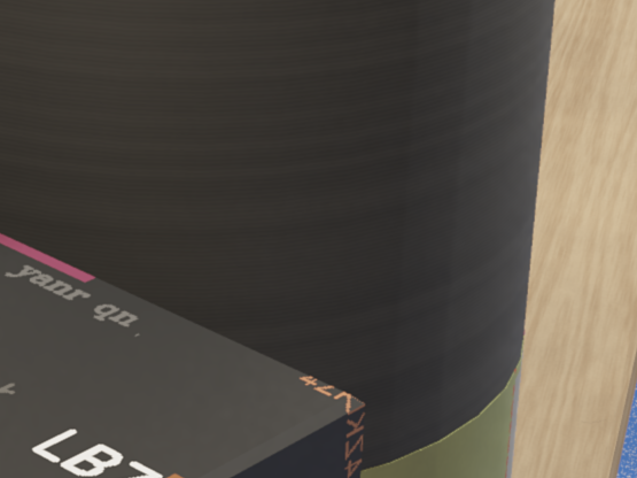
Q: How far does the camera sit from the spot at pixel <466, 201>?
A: 24.2cm
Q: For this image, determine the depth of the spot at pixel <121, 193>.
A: 22.5cm
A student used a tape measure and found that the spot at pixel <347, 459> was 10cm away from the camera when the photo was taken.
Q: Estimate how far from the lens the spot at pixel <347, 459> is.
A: 10cm
